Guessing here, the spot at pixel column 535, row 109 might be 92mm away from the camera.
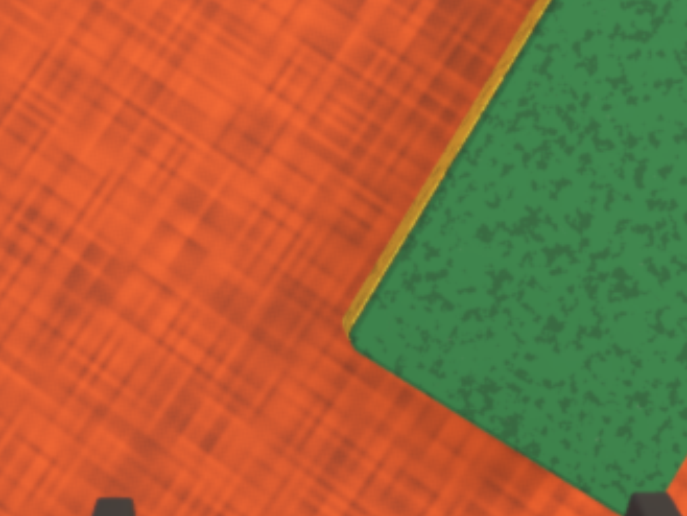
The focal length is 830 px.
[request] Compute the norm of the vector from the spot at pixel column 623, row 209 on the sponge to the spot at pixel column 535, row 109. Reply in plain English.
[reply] Roughly 28mm.
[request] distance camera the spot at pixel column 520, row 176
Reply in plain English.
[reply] That's 179mm.
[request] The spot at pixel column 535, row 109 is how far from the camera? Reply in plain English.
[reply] 179mm, roughly.
